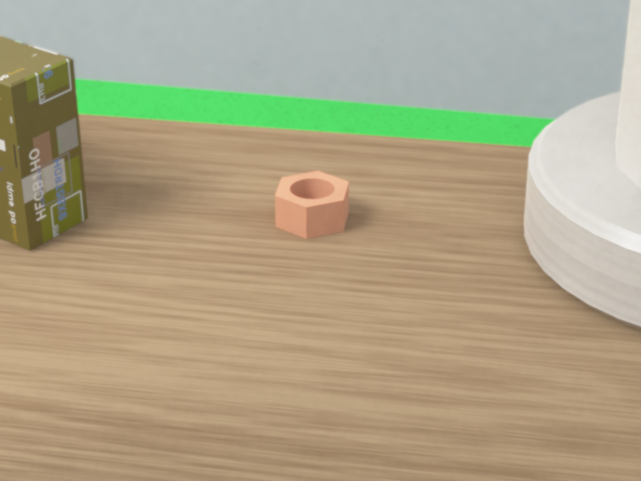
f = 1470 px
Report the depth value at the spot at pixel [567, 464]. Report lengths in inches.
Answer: Estimated at 16.9 inches.
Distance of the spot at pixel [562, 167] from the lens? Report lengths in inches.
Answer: The spot at pixel [562, 167] sits about 20.4 inches away.
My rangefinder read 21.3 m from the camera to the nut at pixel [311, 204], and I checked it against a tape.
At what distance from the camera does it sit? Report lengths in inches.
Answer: I think there's been a mix-up: it looks like 21.3 inches, not 21.3 m.
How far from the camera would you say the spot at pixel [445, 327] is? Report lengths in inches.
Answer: Close to 19.4 inches.
